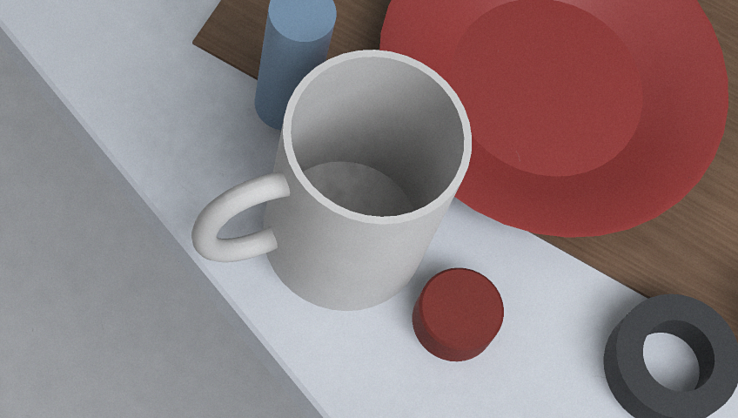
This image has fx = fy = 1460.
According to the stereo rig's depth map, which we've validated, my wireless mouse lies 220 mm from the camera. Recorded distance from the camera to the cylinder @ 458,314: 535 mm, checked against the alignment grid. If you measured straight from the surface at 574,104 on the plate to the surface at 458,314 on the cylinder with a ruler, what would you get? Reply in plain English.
I get 109 mm.

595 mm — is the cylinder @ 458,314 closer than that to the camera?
Yes

